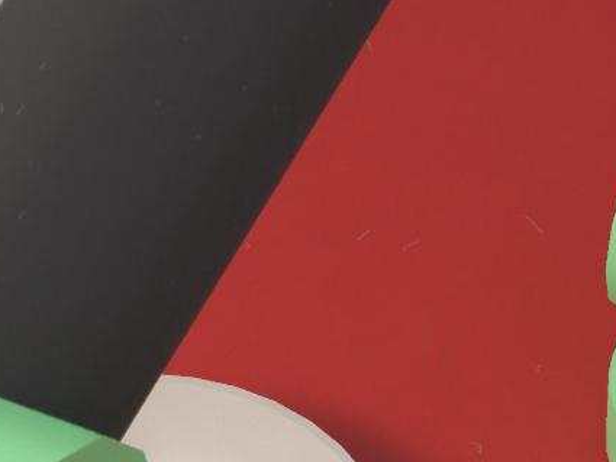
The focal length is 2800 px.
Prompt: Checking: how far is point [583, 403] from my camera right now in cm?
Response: 87.7 cm

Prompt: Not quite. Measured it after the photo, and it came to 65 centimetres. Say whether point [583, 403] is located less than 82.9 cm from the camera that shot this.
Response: yes

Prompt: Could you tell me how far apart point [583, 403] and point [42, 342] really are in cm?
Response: 37.6 cm

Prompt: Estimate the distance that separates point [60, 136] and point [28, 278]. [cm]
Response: 1.6 cm

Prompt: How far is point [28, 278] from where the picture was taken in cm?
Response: 28.7 cm

